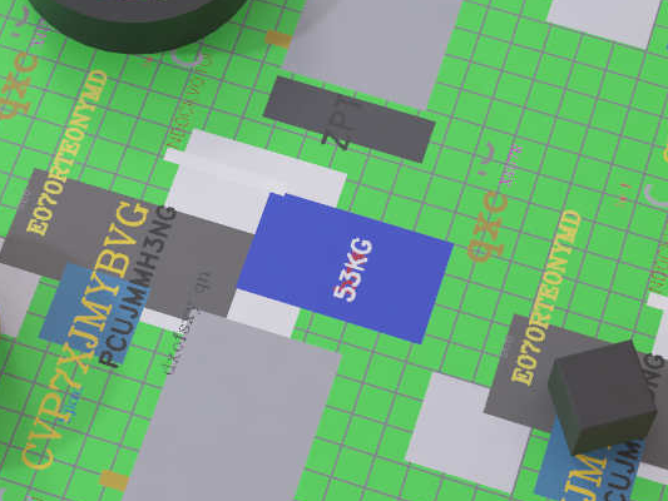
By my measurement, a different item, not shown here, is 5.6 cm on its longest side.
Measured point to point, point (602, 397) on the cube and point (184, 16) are 20.3 cm apart.
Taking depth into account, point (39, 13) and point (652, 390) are 26.1 cm apart.
